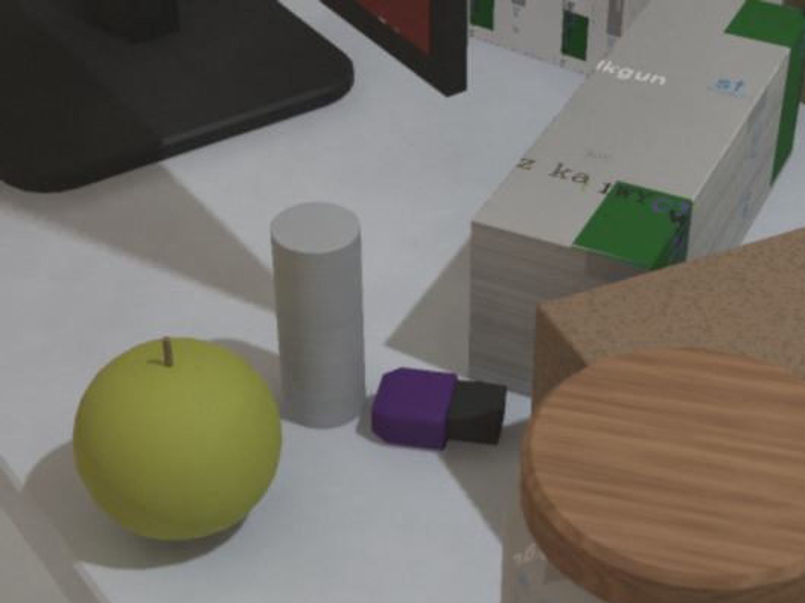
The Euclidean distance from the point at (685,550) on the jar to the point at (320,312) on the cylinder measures 0.243 m.
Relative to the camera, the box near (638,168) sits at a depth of 0.598 m.
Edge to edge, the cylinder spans 0.028 m.
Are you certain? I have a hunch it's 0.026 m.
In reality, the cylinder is 0.028 m wide.
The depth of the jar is 0.344 m.
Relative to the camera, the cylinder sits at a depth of 0.561 m.
